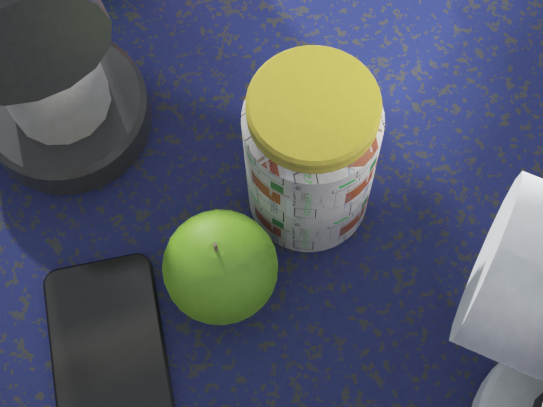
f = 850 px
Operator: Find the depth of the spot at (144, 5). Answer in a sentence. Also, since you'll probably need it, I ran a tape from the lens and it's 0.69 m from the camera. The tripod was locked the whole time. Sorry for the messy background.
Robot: No need to estimate: it's 0.69 m.
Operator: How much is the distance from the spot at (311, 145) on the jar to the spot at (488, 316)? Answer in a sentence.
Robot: It comes to 0.134 m.
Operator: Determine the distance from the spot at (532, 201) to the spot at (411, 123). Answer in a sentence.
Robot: It comes to 0.195 m.
